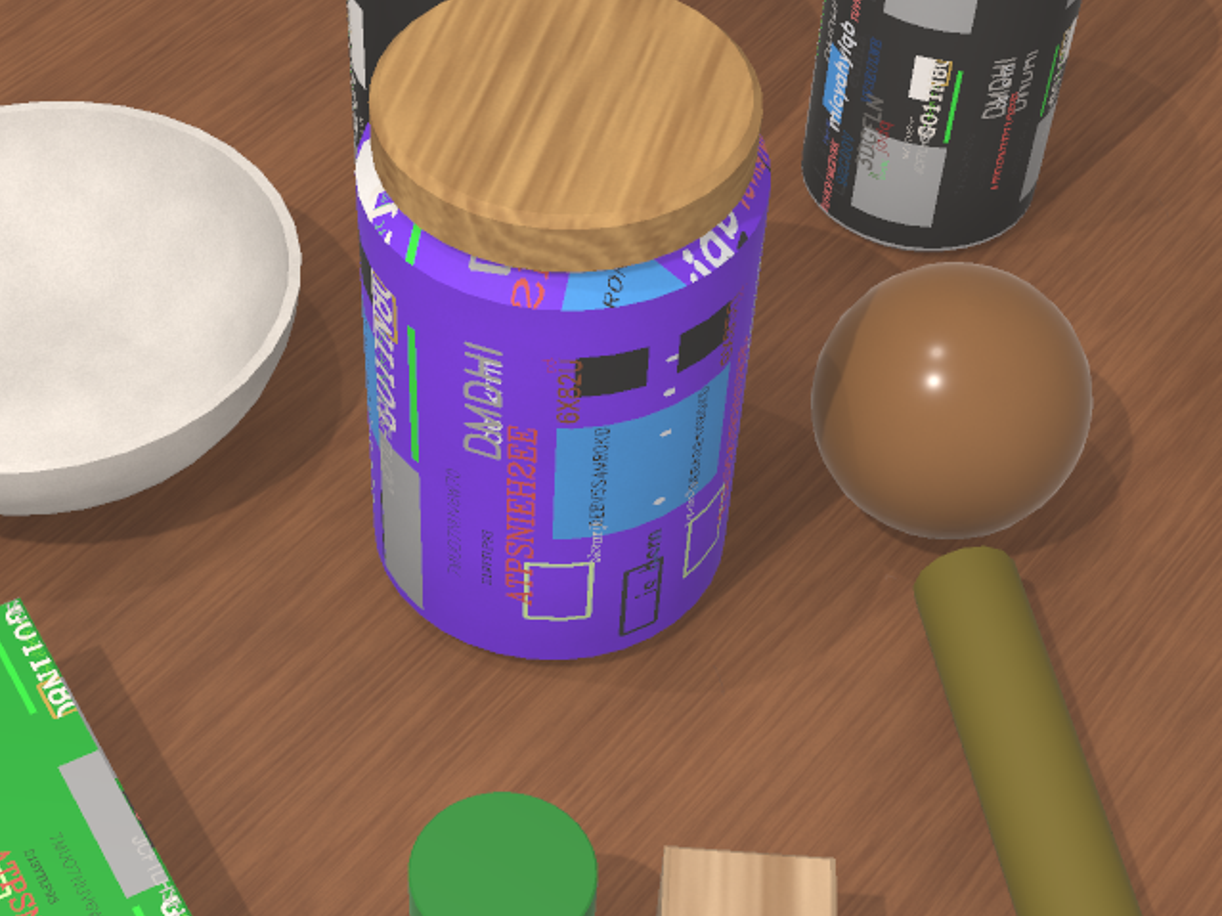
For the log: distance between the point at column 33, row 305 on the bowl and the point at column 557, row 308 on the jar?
214mm
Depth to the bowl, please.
615mm
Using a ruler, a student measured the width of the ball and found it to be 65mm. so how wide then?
65mm
